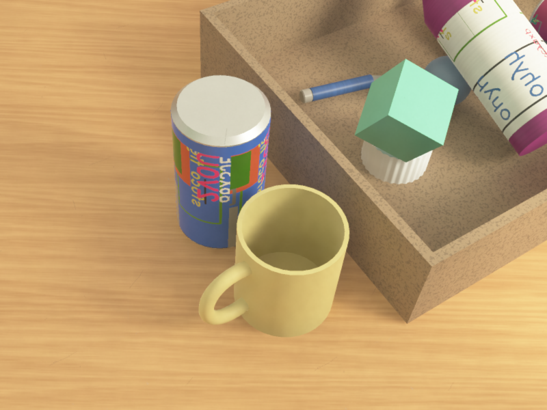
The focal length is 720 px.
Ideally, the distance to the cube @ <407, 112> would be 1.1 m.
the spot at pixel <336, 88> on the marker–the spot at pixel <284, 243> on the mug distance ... 0.18 m
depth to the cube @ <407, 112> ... 0.52 m
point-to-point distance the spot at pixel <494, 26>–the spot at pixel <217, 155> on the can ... 0.26 m
